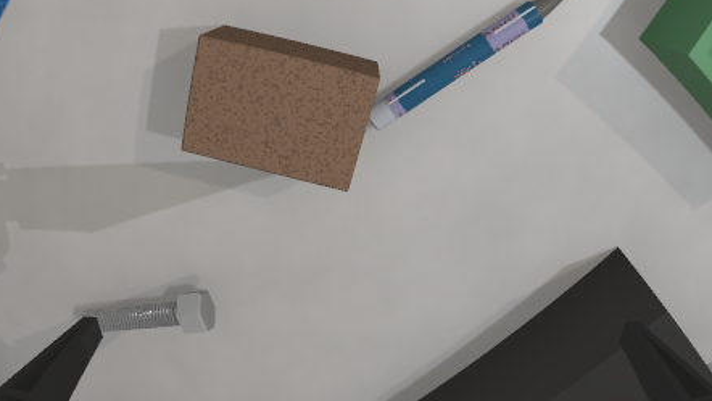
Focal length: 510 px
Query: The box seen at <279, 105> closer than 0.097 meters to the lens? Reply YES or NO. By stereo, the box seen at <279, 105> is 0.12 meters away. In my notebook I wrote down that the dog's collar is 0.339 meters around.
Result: NO
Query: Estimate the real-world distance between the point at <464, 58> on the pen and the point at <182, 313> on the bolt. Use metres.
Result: 0.12 meters
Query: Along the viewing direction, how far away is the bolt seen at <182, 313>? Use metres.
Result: 0.162 meters
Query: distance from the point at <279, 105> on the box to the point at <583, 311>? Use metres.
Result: 0.119 meters
